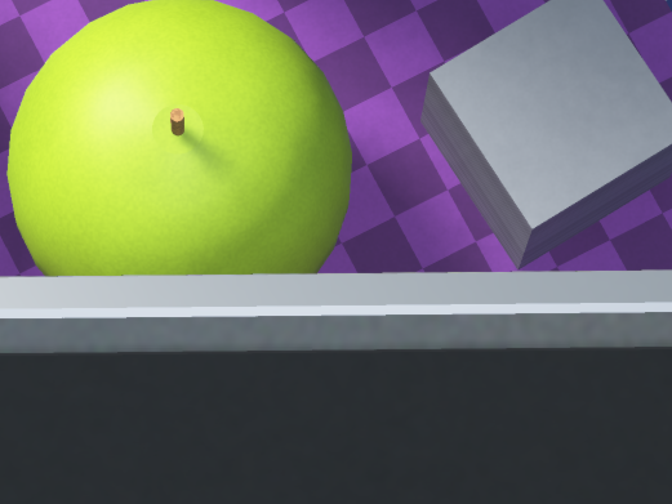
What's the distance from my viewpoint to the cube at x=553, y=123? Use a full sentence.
The cube at x=553, y=123 has a depth from the camera of 69.9 centimeters.

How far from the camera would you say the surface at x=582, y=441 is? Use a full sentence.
The surface at x=582, y=441 is at a depth of 56.1 centimeters.

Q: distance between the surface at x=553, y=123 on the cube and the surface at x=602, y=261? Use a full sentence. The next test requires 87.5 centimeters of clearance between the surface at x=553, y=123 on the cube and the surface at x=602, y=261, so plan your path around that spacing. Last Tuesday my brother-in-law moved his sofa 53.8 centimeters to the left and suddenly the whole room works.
The distance from the surface at x=553, y=123 on the cube to the surface at x=602, y=261 is 4.2 centimeters.

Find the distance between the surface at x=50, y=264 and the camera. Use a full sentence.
The camera sees the surface at x=50, y=264 at a depth of 68.8 centimeters.

